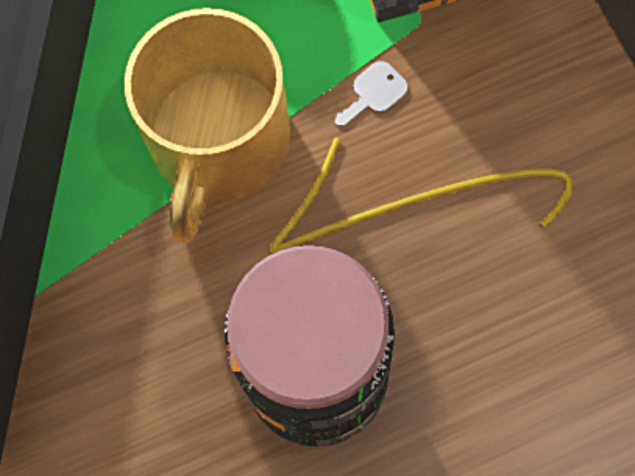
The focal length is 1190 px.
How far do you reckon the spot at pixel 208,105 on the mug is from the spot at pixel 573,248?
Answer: About 22.2 cm apart.
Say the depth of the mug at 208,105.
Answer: 68.2 cm from the camera.
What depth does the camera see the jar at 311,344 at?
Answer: Somewhere near 50.8 cm.
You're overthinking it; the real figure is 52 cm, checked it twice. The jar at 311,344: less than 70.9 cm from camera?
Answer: Yes.
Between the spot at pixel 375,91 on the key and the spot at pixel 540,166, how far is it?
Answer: Straight line: 10.6 cm.
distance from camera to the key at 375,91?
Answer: It's 70 cm away.
